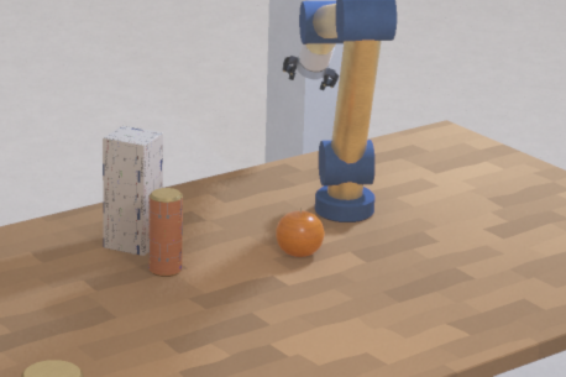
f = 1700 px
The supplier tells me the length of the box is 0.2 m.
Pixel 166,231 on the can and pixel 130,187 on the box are 0.1 m apart.
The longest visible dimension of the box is 0.2 m.
